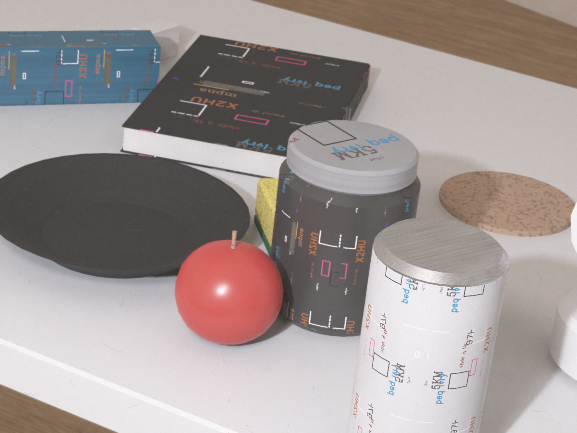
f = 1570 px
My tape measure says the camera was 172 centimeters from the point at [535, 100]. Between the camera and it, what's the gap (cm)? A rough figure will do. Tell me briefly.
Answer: From what you told me, 172 centimeters.
